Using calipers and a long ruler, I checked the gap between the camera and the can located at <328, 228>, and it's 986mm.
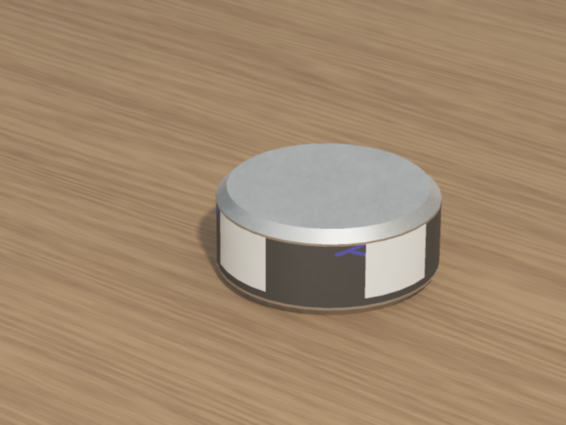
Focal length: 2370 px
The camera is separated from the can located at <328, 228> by 986mm.
